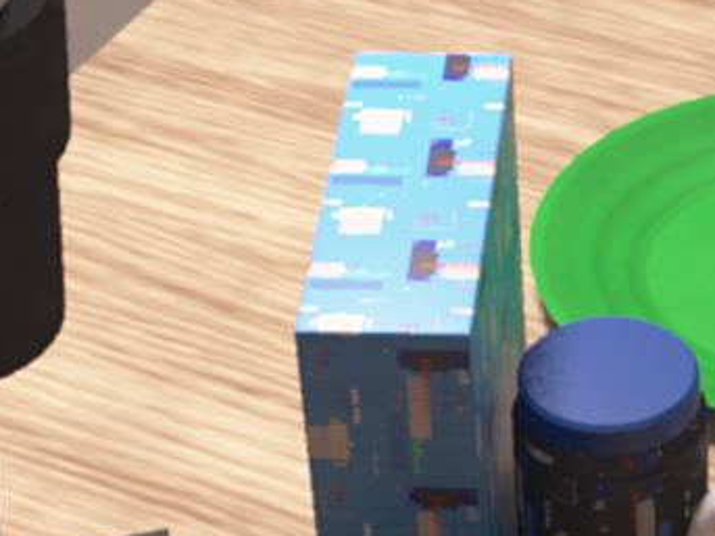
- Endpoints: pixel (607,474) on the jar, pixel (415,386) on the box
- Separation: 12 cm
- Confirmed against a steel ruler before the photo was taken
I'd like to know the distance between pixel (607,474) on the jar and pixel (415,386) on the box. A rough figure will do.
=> 12 cm
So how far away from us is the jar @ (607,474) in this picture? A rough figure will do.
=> approx. 130 cm
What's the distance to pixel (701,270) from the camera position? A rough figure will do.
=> approx. 156 cm
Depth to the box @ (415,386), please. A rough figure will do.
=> approx. 122 cm
